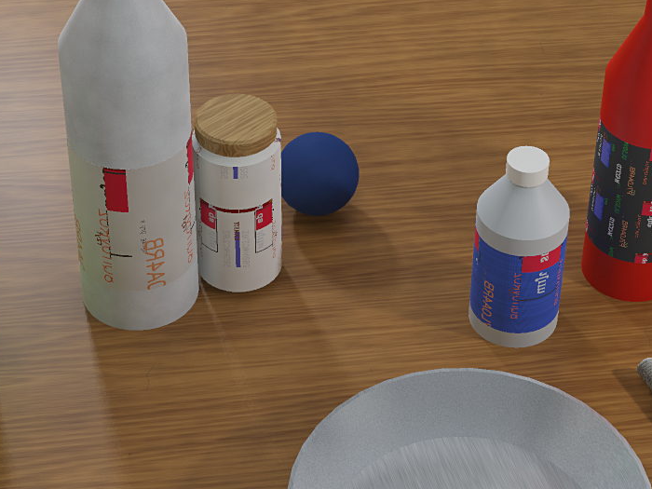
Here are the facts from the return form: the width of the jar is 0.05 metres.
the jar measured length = 0.12 metres
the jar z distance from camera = 1.09 metres
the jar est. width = 0.05 metres
